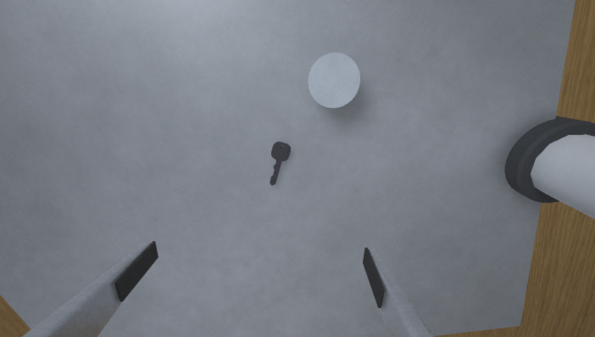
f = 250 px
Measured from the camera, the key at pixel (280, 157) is 27.6 centimetres away.
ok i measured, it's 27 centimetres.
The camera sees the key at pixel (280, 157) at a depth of 27 centimetres.
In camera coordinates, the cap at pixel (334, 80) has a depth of 22.1 centimetres.
